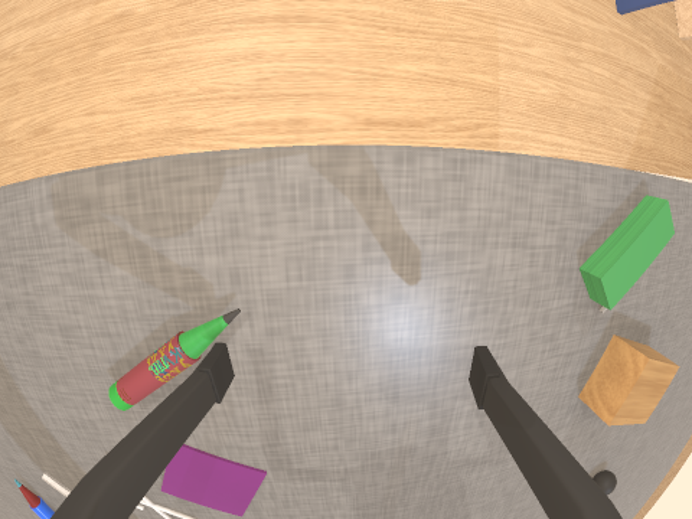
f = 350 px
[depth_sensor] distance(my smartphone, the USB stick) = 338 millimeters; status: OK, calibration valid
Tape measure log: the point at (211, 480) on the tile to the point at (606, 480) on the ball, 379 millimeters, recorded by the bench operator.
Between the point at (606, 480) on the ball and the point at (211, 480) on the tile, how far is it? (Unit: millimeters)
379 millimeters
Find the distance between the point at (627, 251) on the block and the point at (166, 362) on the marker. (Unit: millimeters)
approximately 253 millimeters
